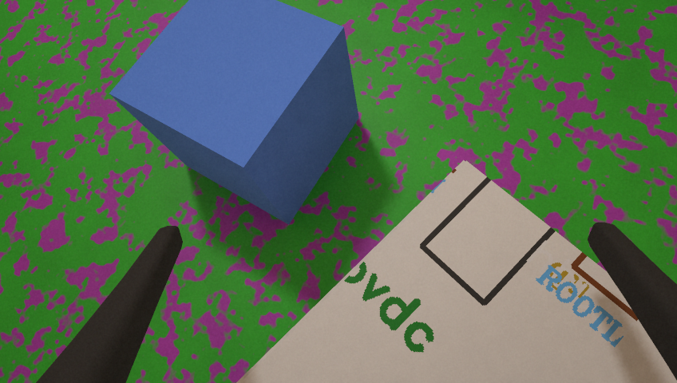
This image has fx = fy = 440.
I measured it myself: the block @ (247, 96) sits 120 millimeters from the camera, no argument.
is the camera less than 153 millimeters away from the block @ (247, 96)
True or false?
True
